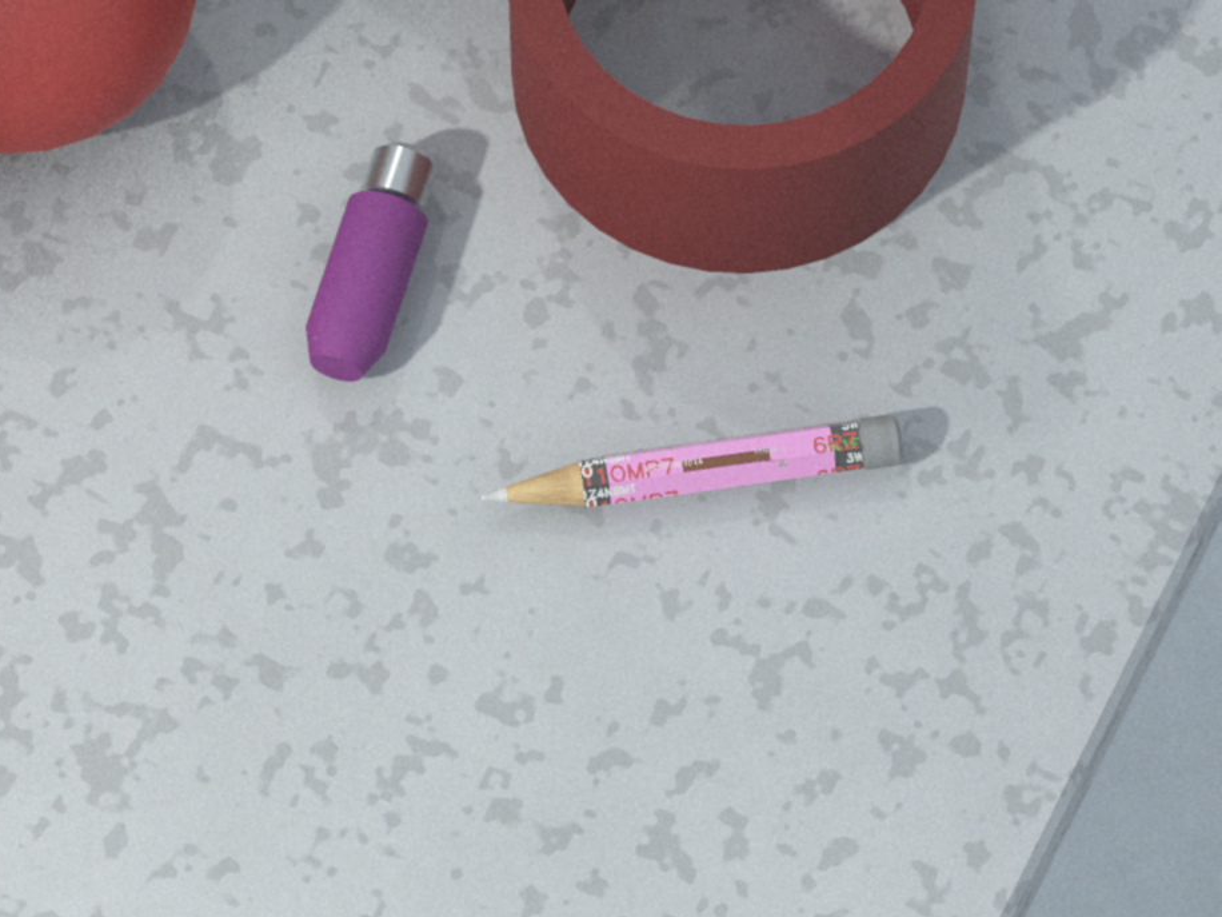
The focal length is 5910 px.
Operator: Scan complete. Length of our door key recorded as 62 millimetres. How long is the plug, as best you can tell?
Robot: 52 millimetres
